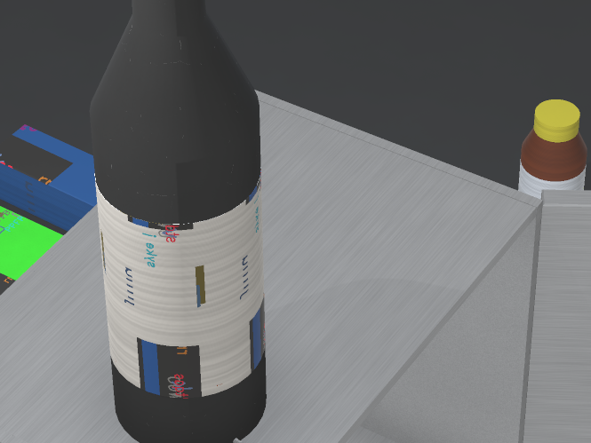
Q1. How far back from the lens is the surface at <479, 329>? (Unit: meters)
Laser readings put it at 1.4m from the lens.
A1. 1.4

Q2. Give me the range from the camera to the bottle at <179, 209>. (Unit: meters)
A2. 1.06

